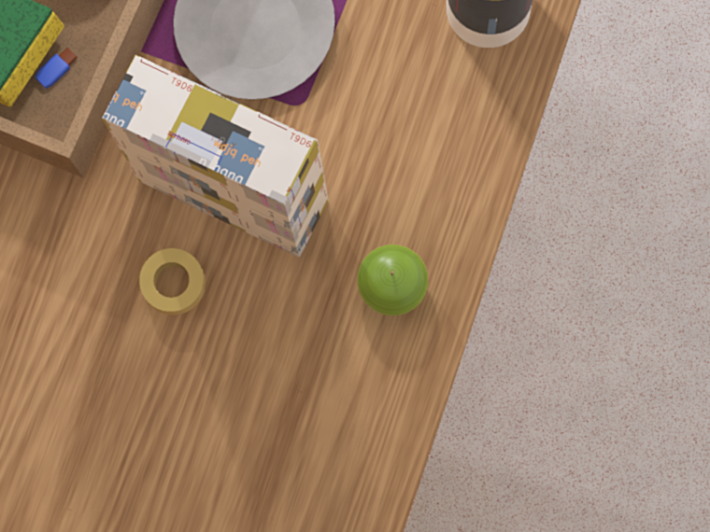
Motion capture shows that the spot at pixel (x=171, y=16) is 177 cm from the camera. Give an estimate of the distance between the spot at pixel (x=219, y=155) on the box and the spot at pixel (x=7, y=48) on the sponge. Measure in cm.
~30 cm
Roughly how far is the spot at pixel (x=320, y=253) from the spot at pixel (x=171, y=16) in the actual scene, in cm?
~26 cm
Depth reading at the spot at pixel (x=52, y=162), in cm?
~173 cm
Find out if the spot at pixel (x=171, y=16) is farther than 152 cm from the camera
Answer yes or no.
yes
